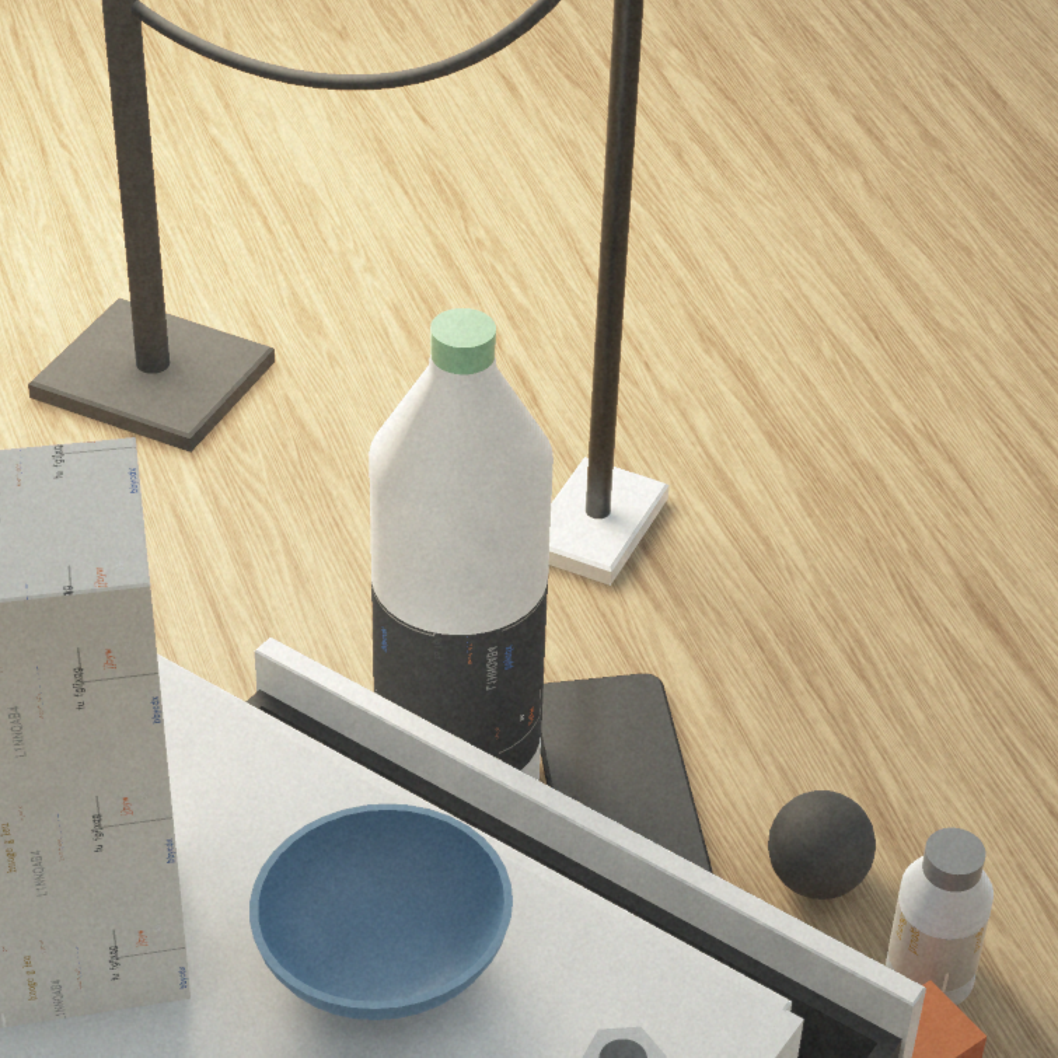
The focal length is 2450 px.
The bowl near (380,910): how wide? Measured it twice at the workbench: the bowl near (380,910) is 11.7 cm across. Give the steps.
Real size ≈ 11.7 cm (given)
So the width is 11.7 cm.
